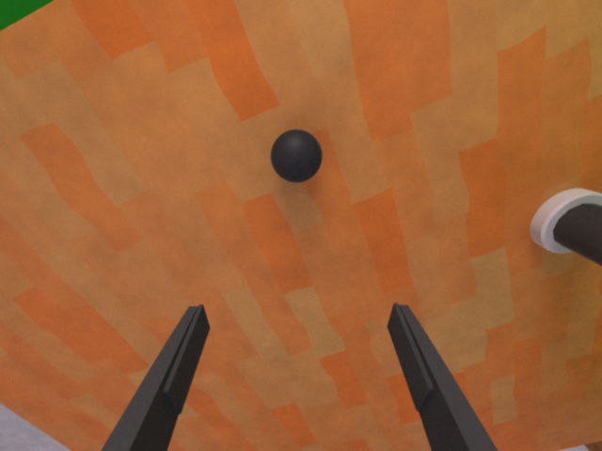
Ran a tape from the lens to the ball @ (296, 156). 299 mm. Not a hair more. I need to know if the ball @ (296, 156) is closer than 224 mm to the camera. no
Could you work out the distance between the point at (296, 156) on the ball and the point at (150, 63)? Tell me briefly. I get 218 mm.
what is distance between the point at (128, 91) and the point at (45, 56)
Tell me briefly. Straight line: 96 mm.
